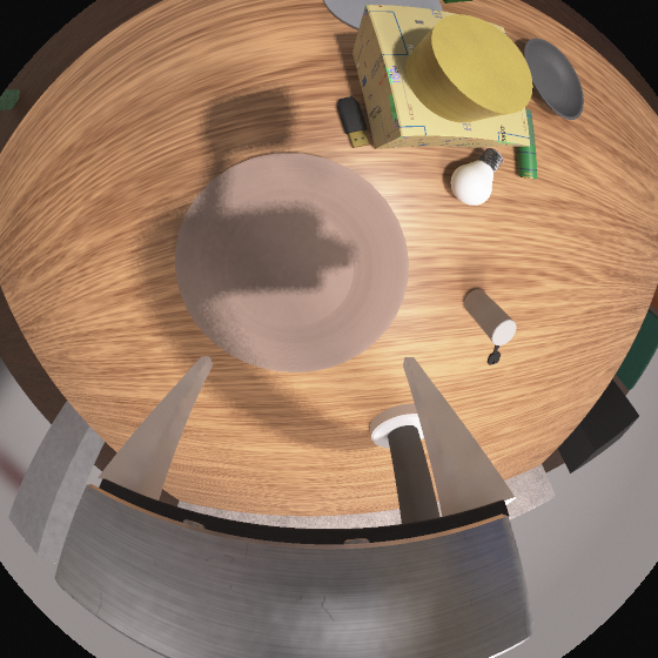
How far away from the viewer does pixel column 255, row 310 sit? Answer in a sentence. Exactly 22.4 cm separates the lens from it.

The camera is 22.4 cm from pixel column 255, row 310.

